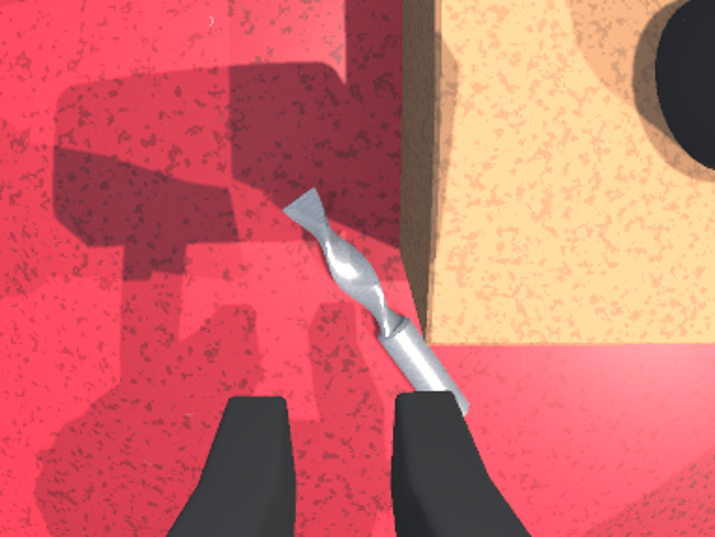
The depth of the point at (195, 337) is 156 mm.
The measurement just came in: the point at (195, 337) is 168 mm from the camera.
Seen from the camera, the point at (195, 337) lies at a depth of 168 mm.
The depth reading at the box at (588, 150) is 83 mm.
